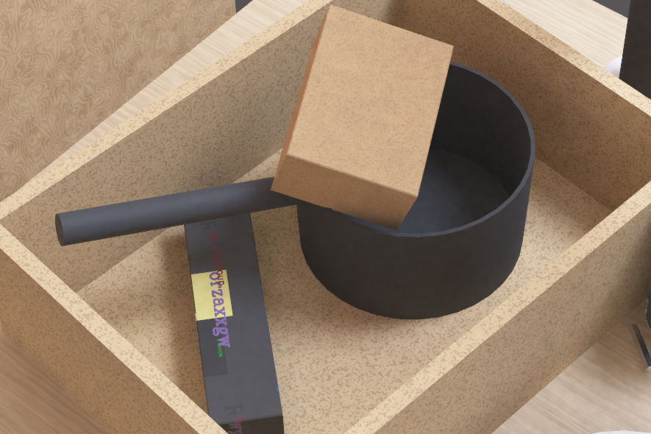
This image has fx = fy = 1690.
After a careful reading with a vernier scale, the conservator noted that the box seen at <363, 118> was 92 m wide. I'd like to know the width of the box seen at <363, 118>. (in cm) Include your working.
92 m can't be right, so I'll go by the picture.
Distance ≈ 111.3 cm
Opposite edges: (297, 98), (431, 137)
Size in pixels = √((431 - 297)² + (137 - 98)²) = 140 px
Real size = distance × size in pixels / focal length = 111.3 × 140 / 1690 = 9.2 cm
